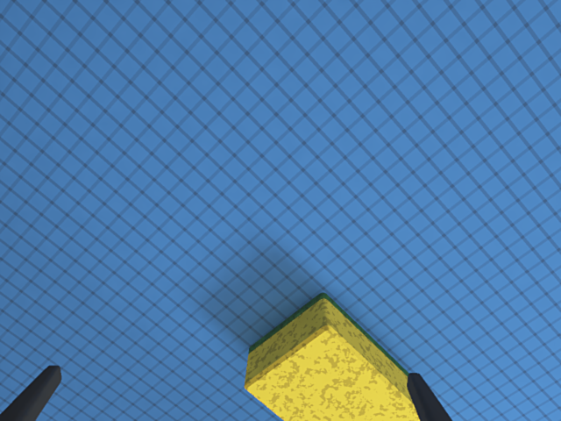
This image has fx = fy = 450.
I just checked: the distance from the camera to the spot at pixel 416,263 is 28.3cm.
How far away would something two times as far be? It works out to 56.6cm.
